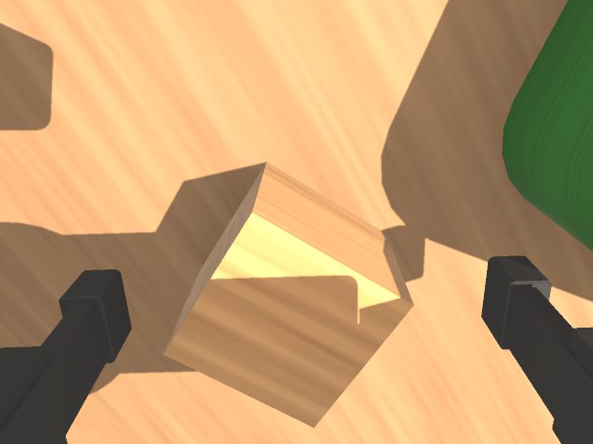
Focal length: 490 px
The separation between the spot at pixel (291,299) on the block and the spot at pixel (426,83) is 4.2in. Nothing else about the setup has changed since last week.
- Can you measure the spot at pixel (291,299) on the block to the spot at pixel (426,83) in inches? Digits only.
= 4.2
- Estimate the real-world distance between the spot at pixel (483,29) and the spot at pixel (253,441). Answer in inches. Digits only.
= 9.3
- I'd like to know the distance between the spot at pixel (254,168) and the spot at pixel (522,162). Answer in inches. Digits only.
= 4.4
